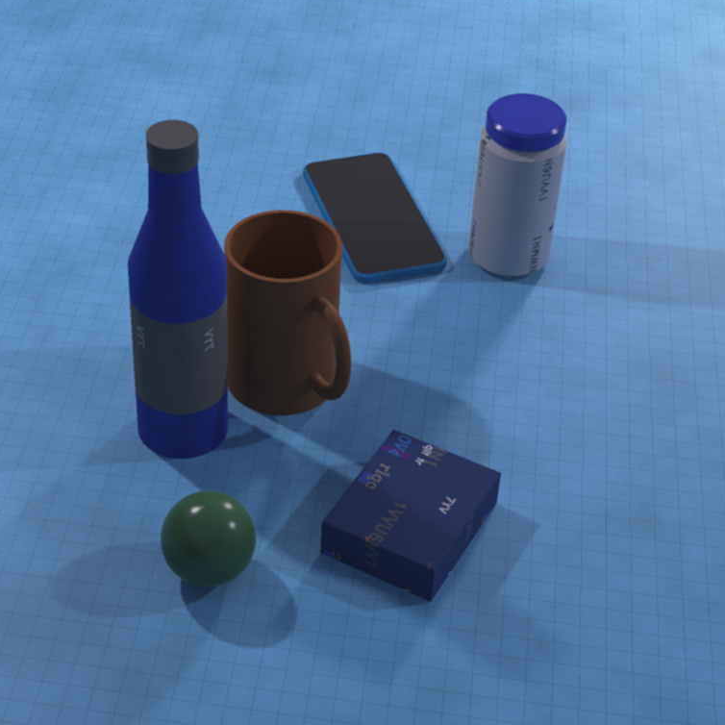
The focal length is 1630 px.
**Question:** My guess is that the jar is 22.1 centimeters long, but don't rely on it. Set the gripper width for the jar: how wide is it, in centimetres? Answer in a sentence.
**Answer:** My estimate is 5.9 centimeters.

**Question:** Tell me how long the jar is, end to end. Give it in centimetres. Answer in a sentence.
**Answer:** It's 13.3 centimeters long.

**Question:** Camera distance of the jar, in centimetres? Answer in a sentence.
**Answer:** The camera is 113.8 centimeters from the jar.

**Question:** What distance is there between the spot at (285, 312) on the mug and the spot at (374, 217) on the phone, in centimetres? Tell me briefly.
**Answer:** Looks like 23.6 centimeters.

